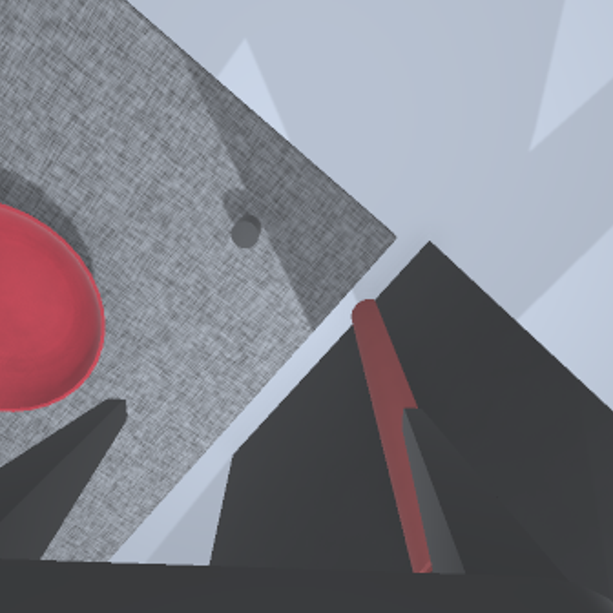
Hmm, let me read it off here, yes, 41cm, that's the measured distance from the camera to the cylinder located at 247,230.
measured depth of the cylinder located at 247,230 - 41cm.
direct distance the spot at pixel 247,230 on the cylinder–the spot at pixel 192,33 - 89.4cm.
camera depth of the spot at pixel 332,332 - 134cm.
